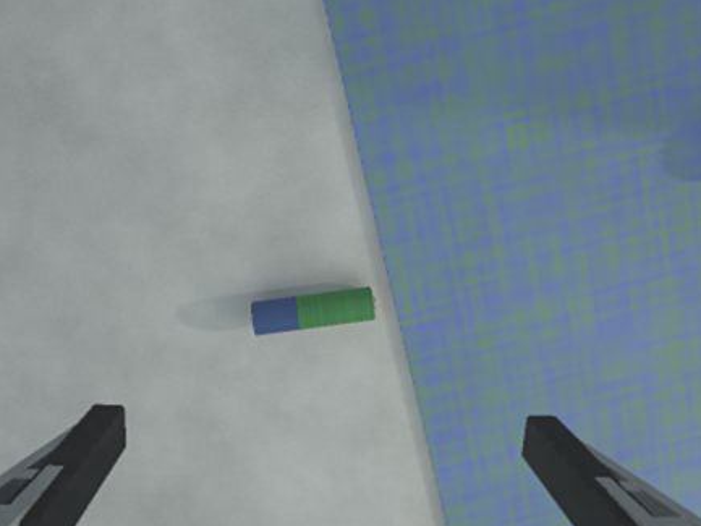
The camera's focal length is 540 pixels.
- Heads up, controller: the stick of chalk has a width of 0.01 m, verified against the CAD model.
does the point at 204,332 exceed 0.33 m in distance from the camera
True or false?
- False.
